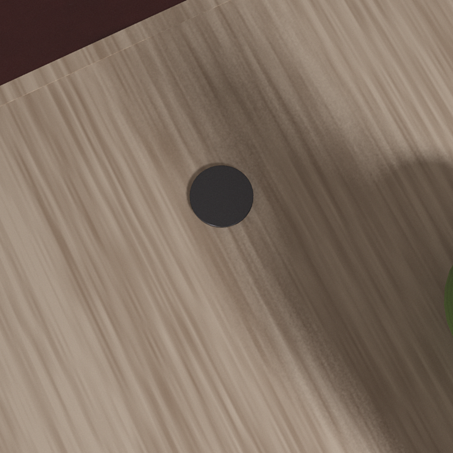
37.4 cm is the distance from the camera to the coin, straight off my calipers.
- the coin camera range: 37.4 cm
